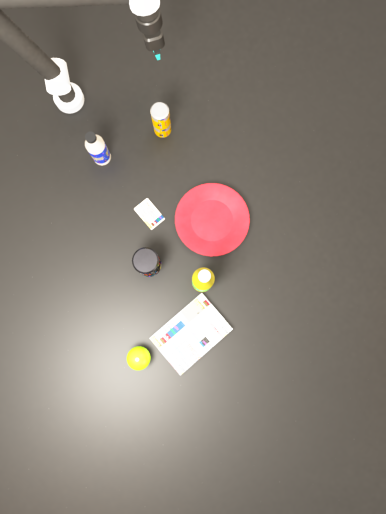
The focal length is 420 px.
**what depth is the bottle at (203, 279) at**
1021 mm

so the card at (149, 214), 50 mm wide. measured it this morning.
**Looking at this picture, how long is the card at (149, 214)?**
84 mm

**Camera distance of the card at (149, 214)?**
1258 mm

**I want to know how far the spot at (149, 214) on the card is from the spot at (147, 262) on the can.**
192 mm

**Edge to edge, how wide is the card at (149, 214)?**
50 mm

